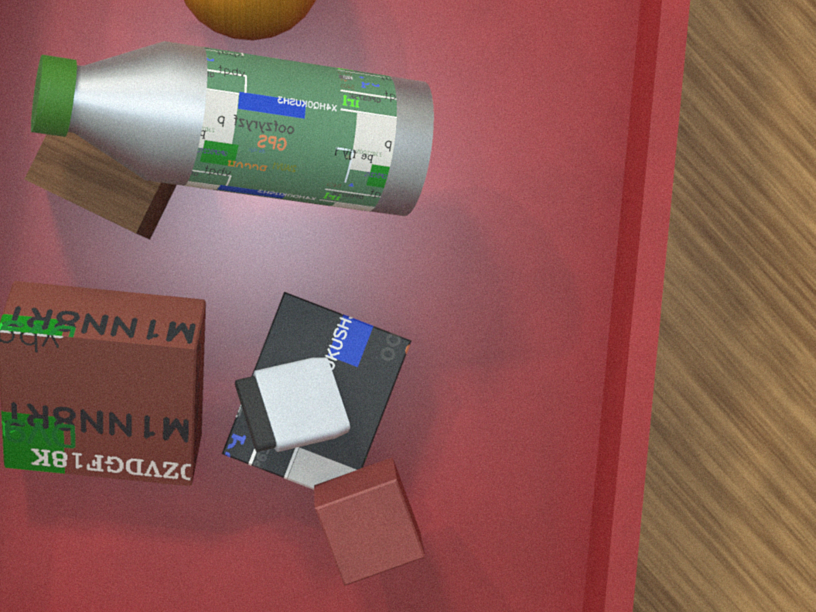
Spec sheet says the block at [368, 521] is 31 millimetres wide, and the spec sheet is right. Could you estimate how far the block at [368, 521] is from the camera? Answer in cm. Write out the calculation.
Physical span ≈ 3.1 cm (as stated)
Edge pixels: (325, 536), (410, 506)
Apparent span = √((410 − 325)² + (536 − 506)²) = 90 px
Focal length ≈ 2020 px
Distance from the camera = focal length × physical span / apparent span = 2020 × 3.1 / 90 = 69.6 cm
